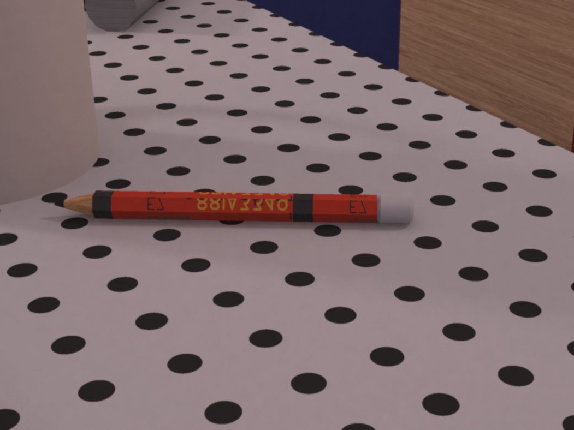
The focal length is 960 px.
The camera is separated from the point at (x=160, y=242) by 28.3 cm.
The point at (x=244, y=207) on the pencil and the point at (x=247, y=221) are 0.6 cm apart.
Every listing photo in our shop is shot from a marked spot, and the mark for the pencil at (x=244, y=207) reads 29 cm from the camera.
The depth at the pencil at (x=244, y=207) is 29 cm.
